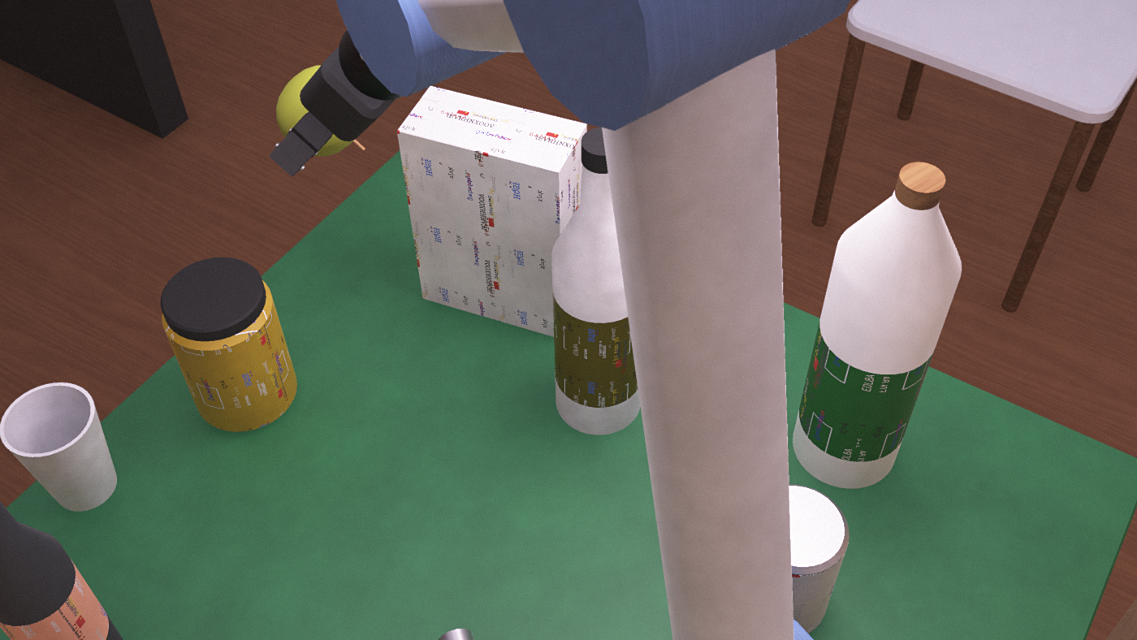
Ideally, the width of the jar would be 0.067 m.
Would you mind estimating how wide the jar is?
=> Just about 0.086 m.
